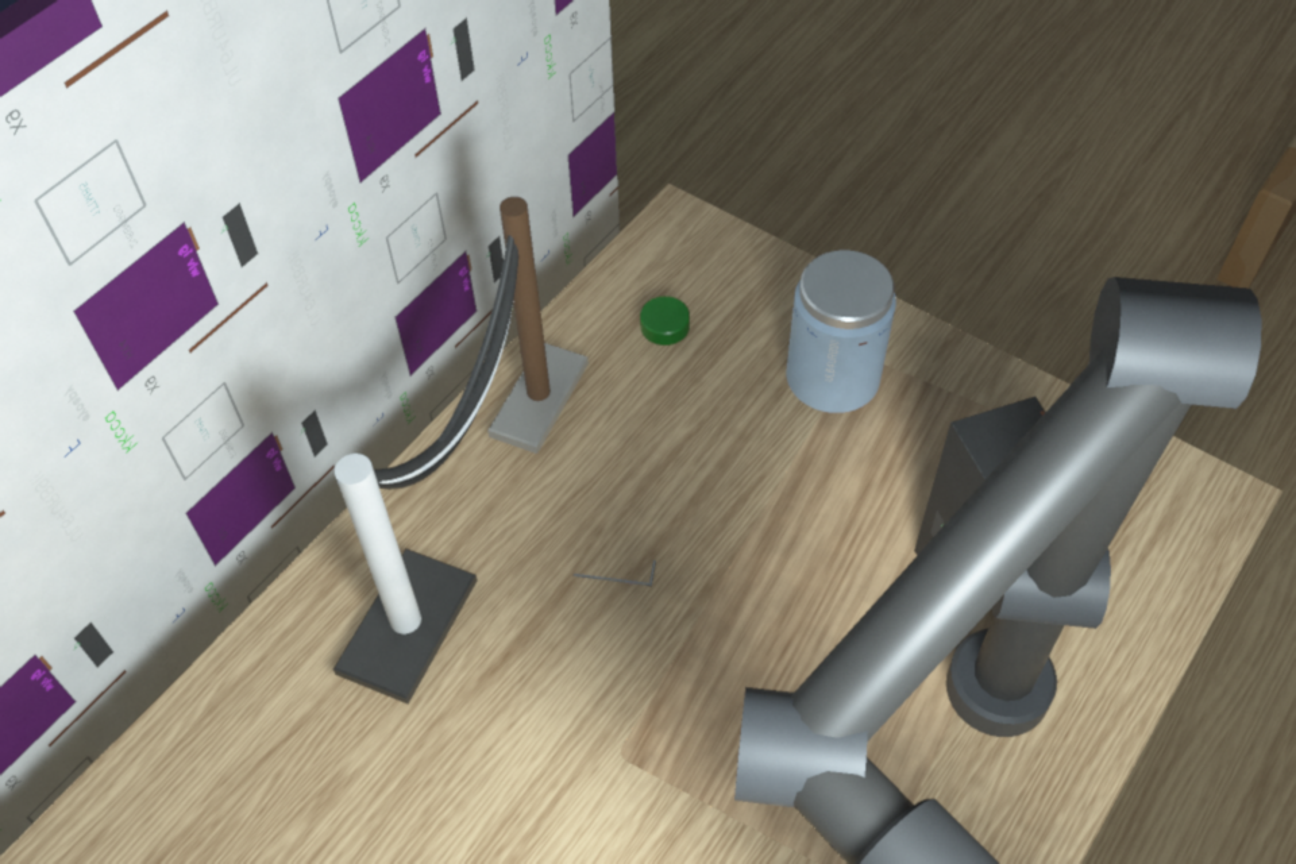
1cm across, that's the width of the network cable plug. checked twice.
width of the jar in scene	9cm
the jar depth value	119cm
